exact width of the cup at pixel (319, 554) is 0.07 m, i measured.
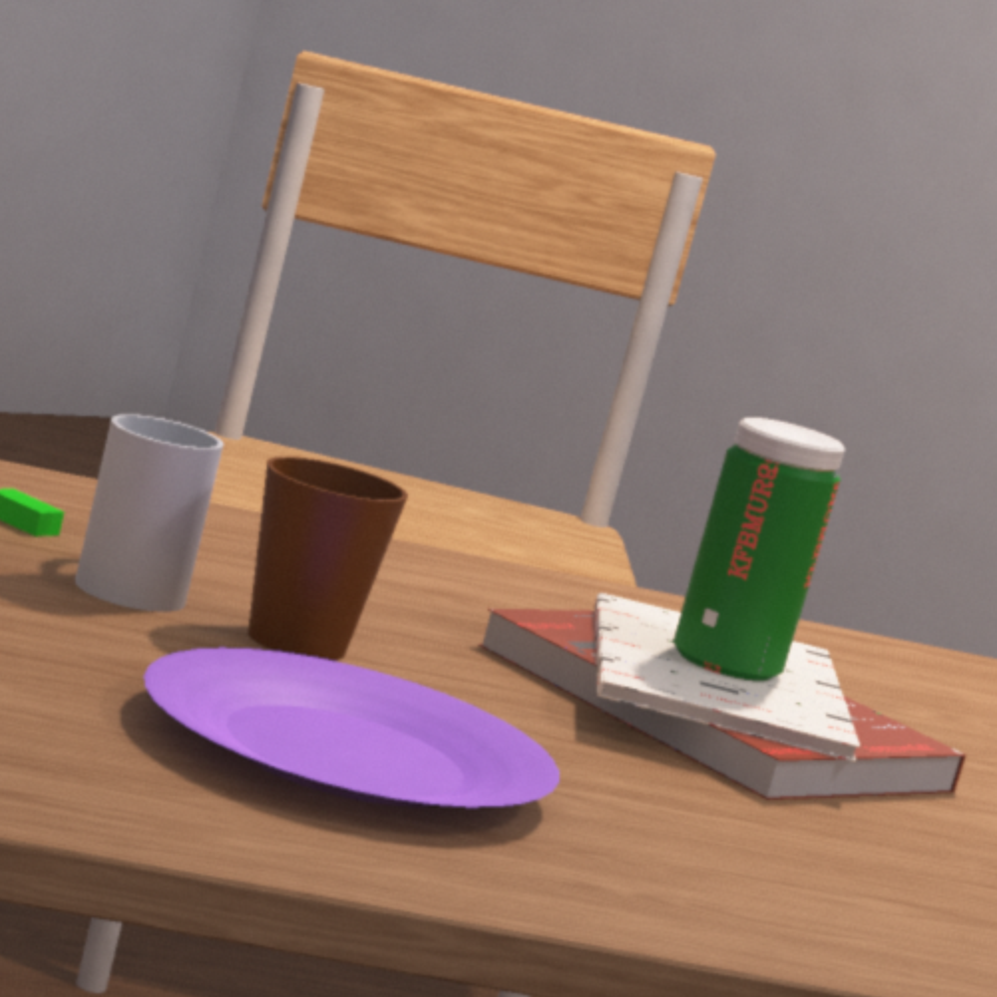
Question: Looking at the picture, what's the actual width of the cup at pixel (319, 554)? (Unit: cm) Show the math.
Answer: Physical span ≈ 7.0 cm (given)
There's nothing to calculate: the width is 7.0 cm.
